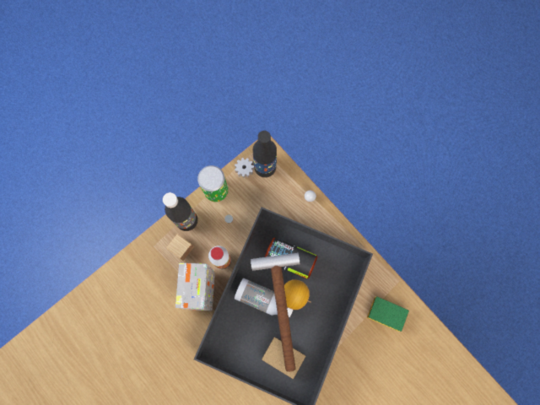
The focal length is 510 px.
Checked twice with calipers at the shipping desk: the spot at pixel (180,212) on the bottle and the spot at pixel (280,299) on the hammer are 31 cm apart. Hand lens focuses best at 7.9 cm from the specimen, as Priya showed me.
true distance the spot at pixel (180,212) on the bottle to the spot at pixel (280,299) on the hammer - 31 cm.
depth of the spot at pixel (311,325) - 128 cm.
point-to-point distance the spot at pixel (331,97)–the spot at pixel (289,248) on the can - 134.9 cm.
